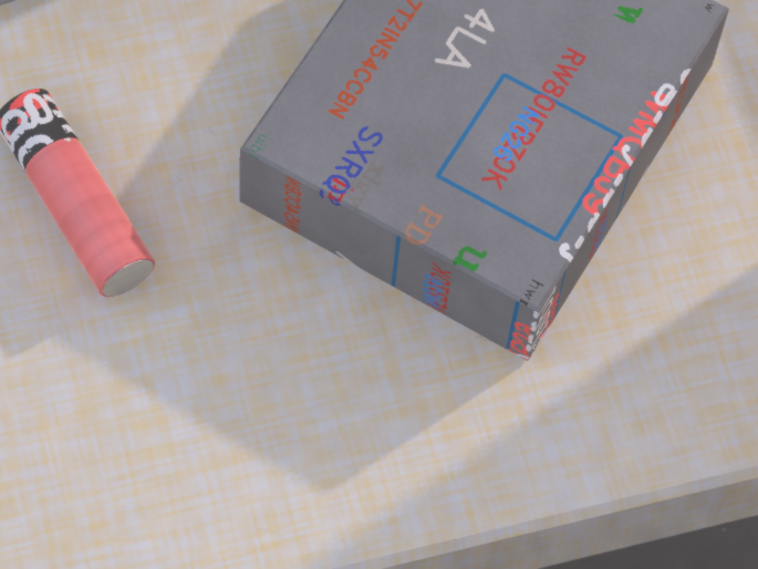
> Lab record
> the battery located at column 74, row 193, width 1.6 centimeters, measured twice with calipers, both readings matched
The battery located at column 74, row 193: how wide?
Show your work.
Actual size ≈ 1.6 cm (as stated)
So the width is 1.6 cm.
